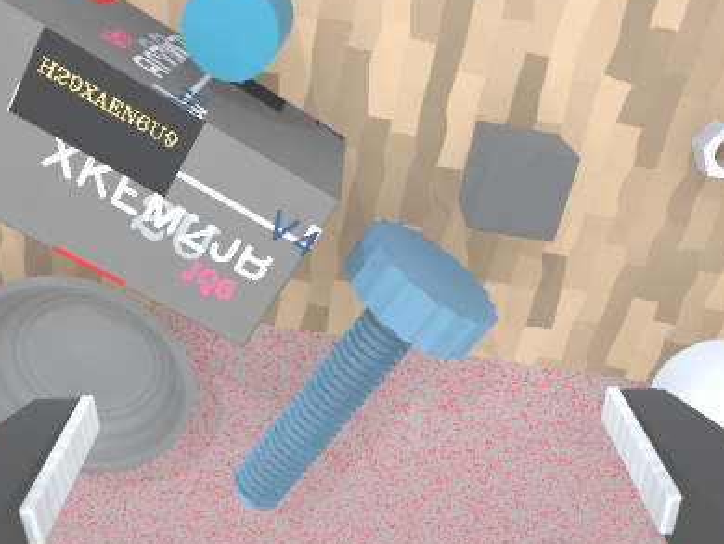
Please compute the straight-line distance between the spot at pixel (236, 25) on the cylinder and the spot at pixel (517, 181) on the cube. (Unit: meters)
0.087 meters
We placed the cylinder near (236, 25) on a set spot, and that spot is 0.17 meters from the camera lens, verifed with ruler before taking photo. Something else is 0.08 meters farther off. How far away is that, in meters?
0.25 meters
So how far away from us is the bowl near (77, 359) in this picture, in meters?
0.256 meters
